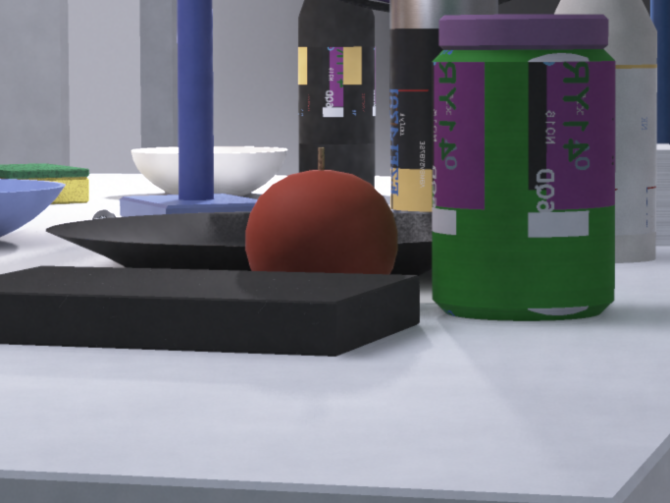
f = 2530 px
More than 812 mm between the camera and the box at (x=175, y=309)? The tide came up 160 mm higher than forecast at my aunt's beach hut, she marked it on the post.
Yes.
